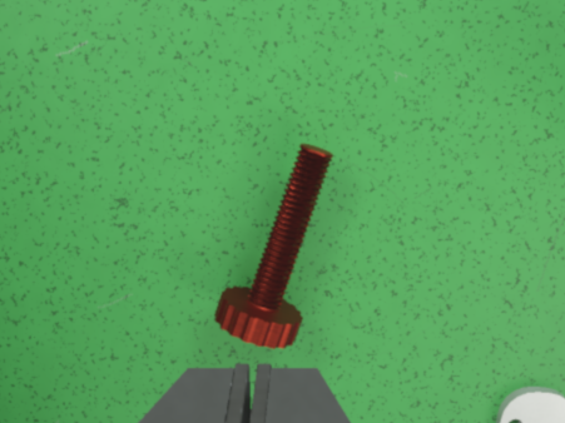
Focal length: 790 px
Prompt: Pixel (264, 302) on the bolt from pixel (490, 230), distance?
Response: 5.6 cm

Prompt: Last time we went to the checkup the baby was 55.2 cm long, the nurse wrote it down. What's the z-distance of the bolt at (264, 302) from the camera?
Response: 17.5 cm

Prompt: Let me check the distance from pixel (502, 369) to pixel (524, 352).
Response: 0.7 cm

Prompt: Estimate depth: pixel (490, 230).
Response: 18.4 cm

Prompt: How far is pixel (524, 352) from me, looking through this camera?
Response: 19.2 cm

